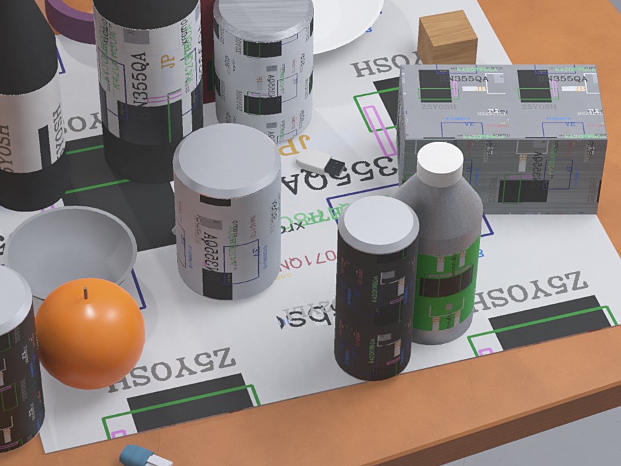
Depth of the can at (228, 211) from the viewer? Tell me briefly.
The depth of the can at (228, 211) is 1.51 m.
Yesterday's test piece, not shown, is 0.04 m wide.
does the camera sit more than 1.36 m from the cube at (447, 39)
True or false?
true
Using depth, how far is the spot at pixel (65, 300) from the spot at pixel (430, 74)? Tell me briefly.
Straight-line distance, the spot at pixel (65, 300) to the spot at pixel (430, 74): 0.34 m.
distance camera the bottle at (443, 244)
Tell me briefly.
The bottle at (443, 244) is at a depth of 1.48 m.
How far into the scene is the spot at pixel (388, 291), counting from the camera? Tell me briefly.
The range from the camera to the spot at pixel (388, 291) is 1.46 m.
